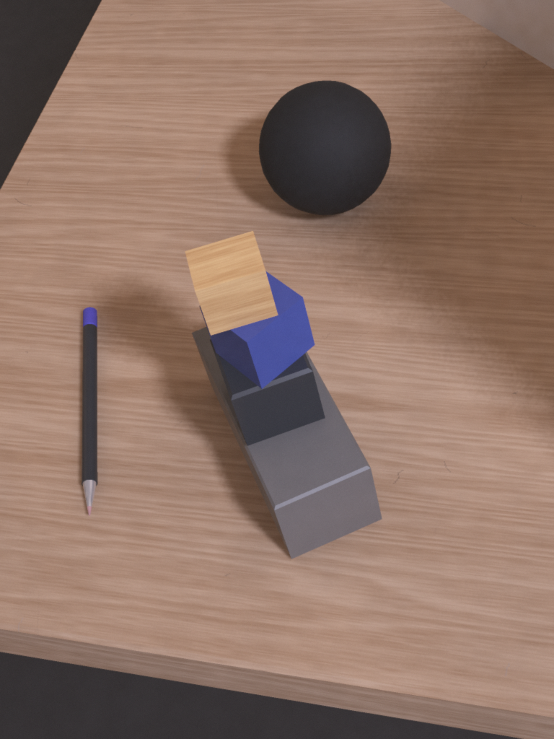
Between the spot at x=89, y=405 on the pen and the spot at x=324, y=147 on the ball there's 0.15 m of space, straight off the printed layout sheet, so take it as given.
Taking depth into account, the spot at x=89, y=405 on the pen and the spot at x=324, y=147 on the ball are 0.15 m apart.
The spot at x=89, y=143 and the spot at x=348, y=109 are 0.17 m apart.
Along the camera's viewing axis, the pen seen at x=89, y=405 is 0.497 m out.
